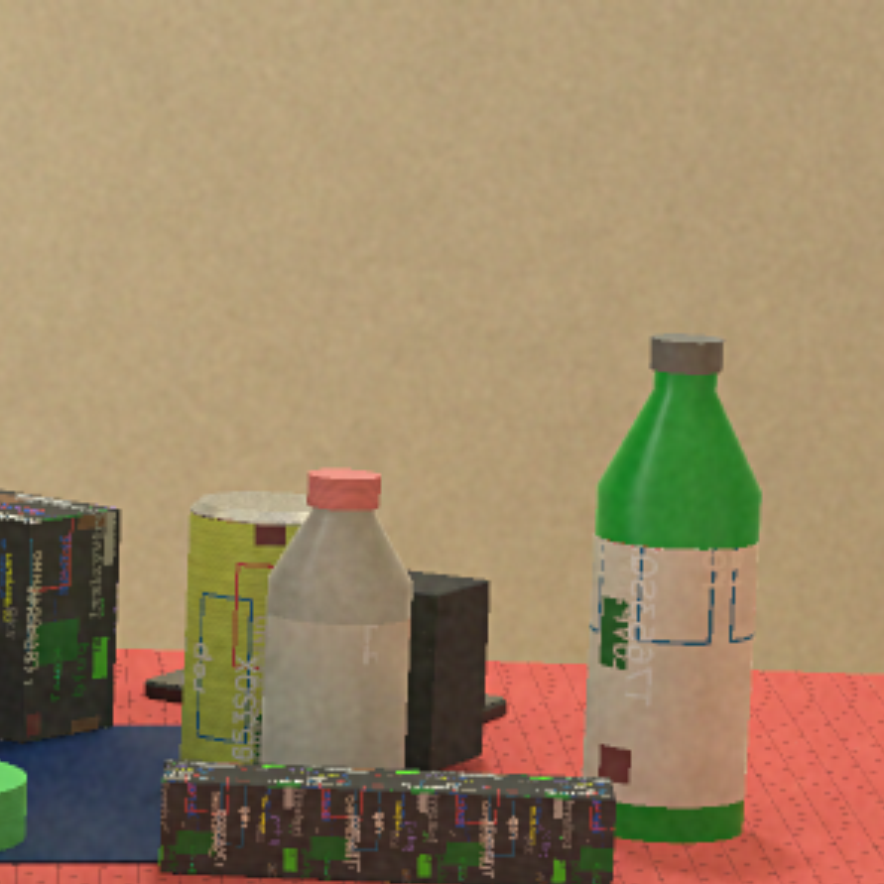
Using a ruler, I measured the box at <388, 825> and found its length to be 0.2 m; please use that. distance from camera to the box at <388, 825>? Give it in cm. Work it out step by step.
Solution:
Actual size ≈ 20.0 cm (your figure)
Opposite edges: (161, 816), (613, 835)
Size in pixels = sqrt((613 - 161)^2 + (835 - 816)^2) = 452 px
Focal length ≈ 6080 px
Distance = focal length * actual size / size in pixels = 6080 * 20.0 / 452 = 269.0 cm
